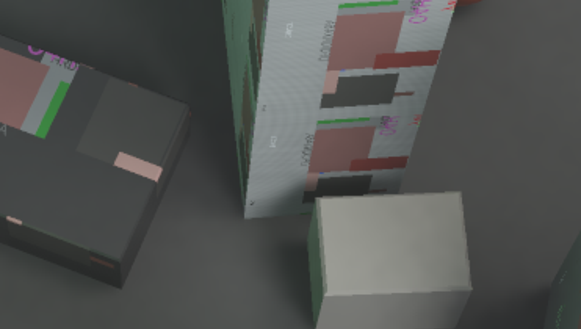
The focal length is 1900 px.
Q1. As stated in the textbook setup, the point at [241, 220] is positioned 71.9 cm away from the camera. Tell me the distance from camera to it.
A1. 71.9 cm

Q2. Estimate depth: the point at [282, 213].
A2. 71.8 cm

